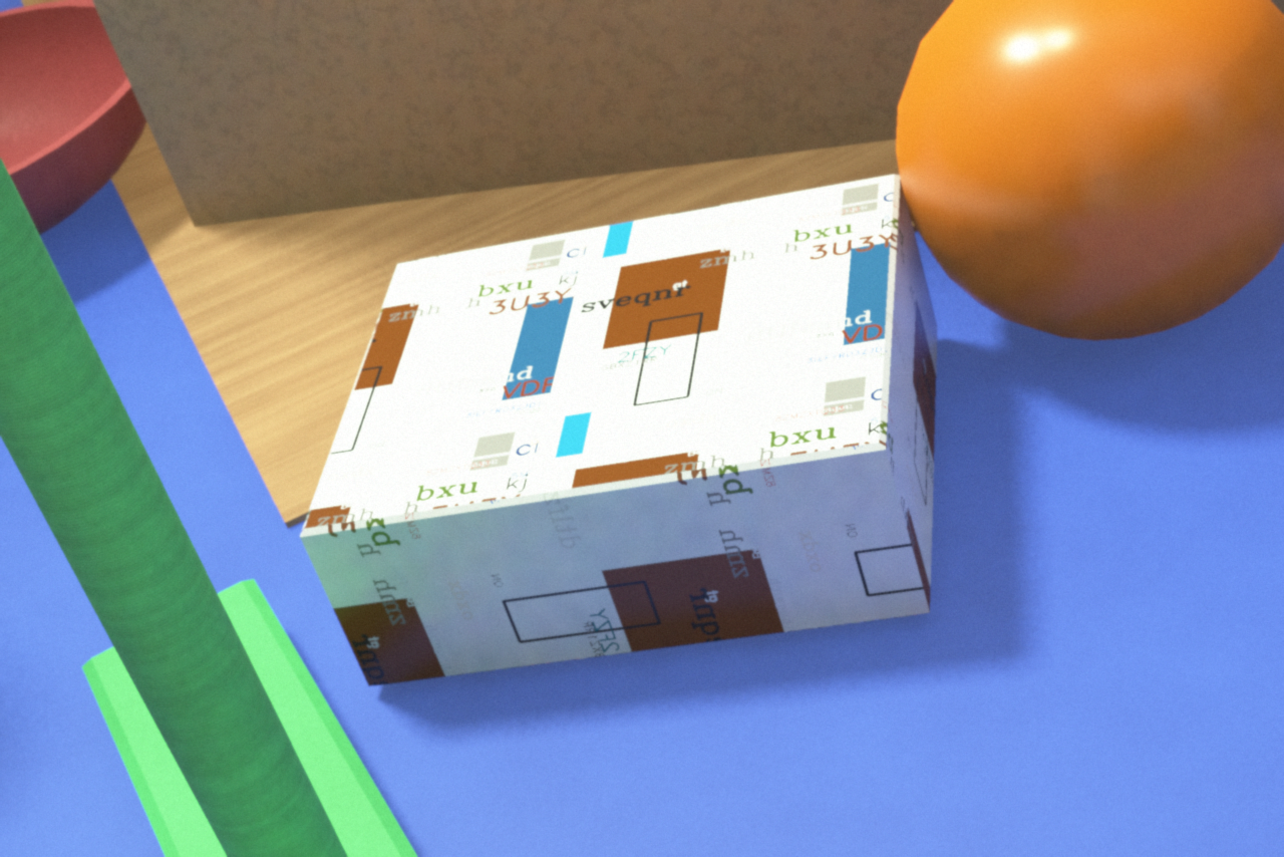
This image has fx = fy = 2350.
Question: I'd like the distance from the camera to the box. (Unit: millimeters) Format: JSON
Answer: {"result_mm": 337}

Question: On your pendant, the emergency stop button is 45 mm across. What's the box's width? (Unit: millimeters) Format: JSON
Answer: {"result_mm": 96}

